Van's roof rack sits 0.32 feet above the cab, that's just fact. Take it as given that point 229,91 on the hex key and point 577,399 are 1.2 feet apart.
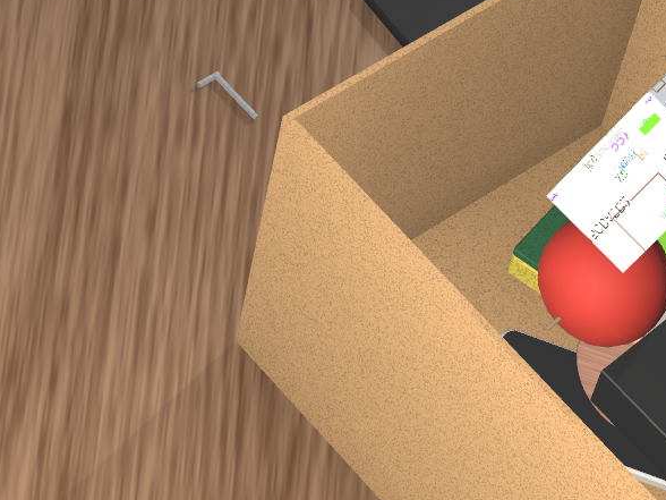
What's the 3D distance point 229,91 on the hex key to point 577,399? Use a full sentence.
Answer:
The 3D distance between point 229,91 on the hex key and point 577,399 comes to 1.2 feet.
